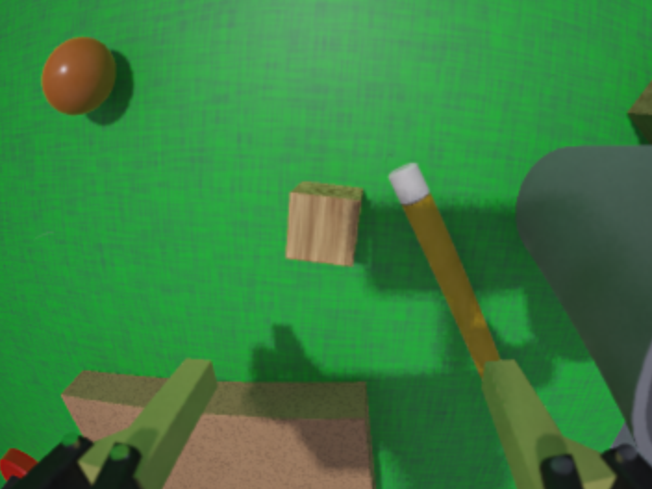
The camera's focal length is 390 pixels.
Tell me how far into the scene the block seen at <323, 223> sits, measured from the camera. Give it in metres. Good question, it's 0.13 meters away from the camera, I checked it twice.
0.13 meters
